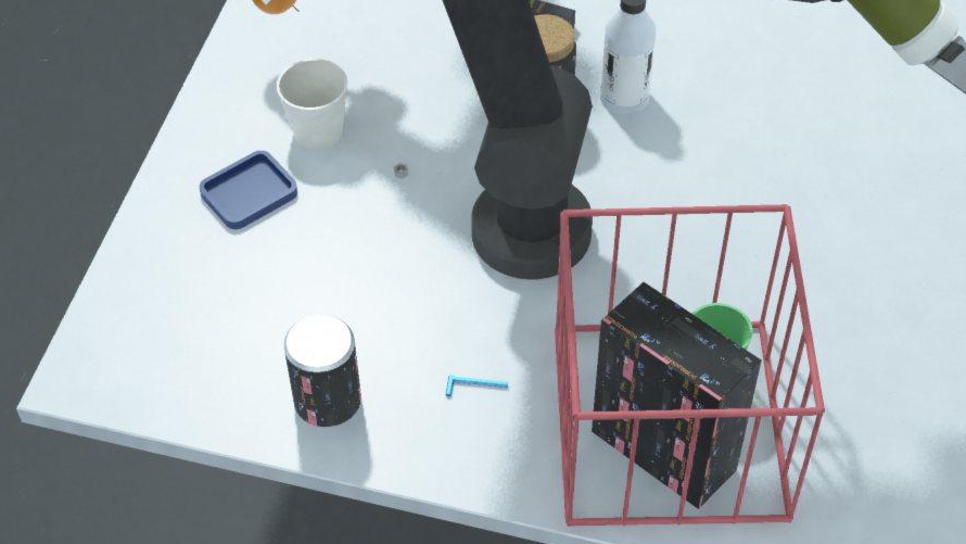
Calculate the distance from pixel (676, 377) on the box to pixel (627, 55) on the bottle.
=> roughly 0.54 m
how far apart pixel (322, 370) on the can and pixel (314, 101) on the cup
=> roughly 0.48 m
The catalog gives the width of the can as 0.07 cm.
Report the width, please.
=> 0.07 cm can't be right. It looks like about 0.07 m.
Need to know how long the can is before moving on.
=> roughly 0.12 m
